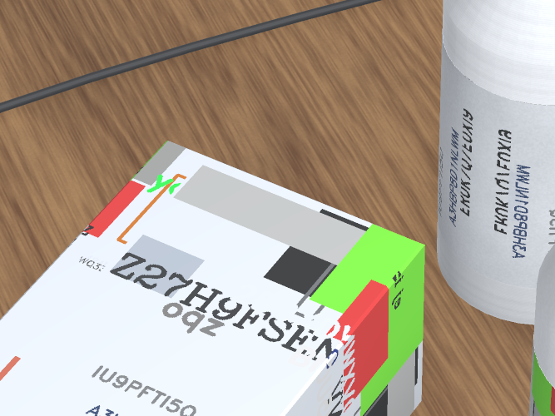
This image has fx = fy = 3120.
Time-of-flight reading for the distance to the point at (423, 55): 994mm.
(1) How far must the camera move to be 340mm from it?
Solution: That would be 654mm.
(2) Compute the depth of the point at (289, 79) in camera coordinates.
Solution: It's 987mm away.
